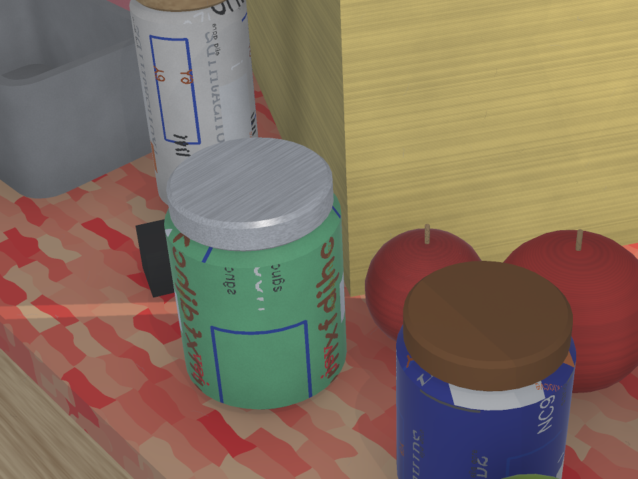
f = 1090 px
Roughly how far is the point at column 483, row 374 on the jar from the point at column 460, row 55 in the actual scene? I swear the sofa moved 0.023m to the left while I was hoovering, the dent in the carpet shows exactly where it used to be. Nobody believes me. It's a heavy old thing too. approx 0.181m
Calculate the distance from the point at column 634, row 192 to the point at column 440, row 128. Approximately 0.127m.
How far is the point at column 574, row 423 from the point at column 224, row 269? About 0.177m apart.
